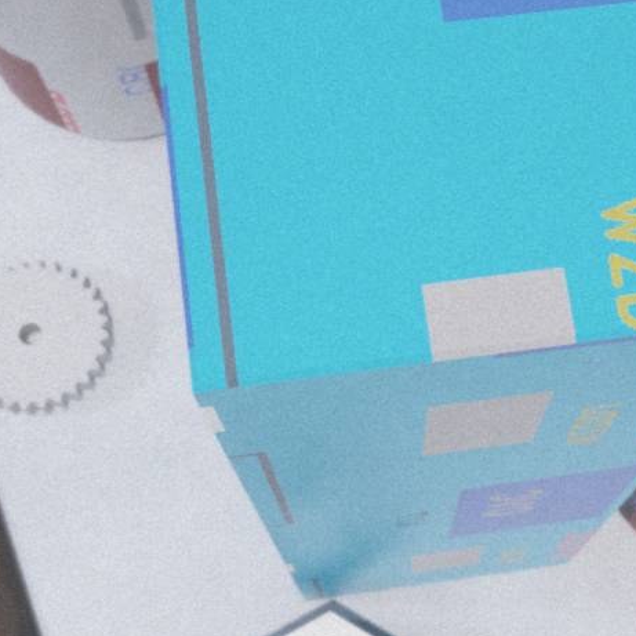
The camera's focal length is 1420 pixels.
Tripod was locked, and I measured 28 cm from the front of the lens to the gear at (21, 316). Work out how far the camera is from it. 28 cm
